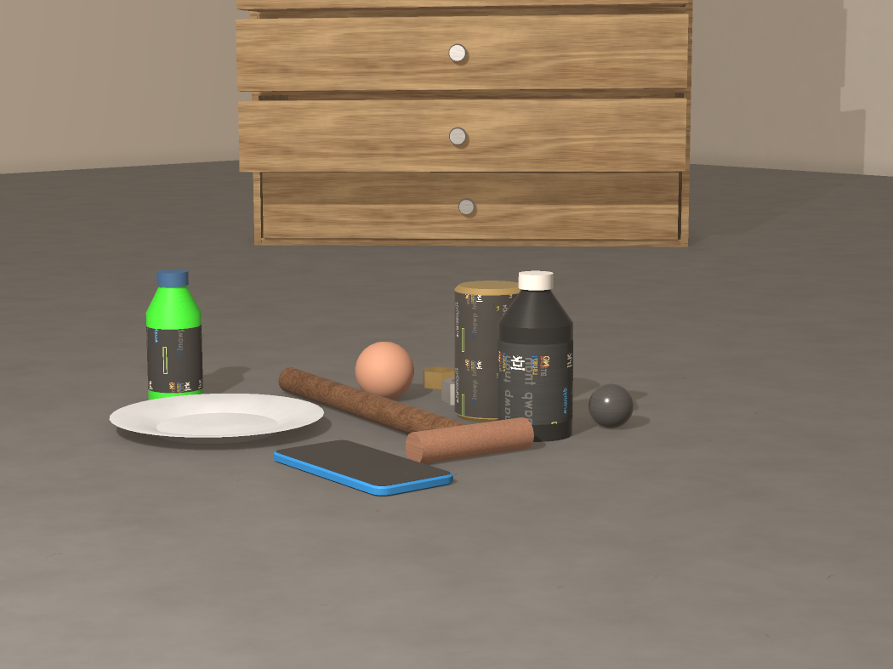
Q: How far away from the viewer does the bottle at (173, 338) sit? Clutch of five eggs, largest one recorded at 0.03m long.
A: Estimated at 1.69m.
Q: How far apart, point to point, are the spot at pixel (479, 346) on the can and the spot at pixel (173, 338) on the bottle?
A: They're about 0.29m apart.
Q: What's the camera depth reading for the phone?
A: Close to 1.42m.
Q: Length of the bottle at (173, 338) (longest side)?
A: Probably 0.12m.
